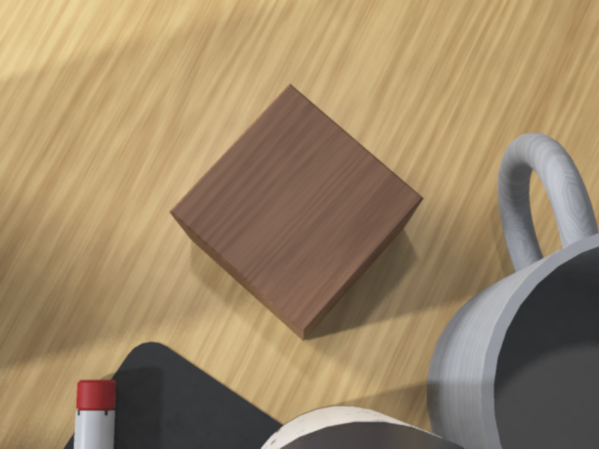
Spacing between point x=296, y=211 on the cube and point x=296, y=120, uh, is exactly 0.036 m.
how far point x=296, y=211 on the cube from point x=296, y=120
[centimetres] 3.6cm
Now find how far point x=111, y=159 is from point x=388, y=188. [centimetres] About 14.4cm
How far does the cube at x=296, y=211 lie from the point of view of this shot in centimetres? About 34cm
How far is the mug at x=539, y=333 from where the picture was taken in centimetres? About 39.6cm
